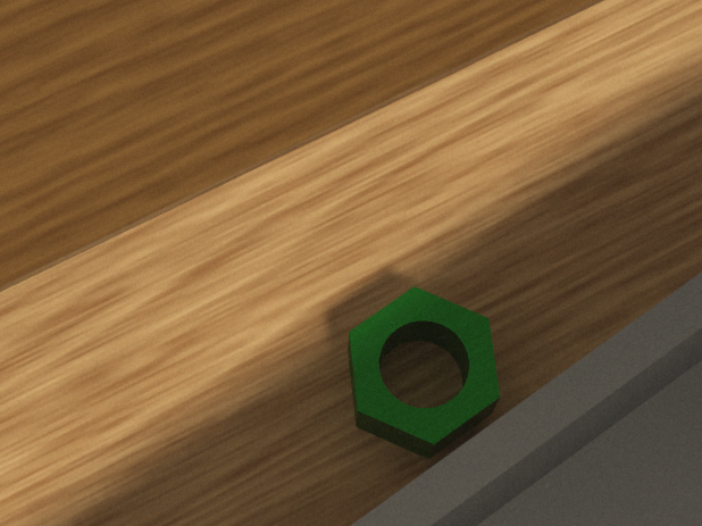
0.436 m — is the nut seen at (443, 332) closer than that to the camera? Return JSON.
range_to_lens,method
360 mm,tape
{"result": true}
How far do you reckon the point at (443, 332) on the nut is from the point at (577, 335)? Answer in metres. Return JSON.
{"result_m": 0.035}
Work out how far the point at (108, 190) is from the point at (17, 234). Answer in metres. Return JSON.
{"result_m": 0.076}
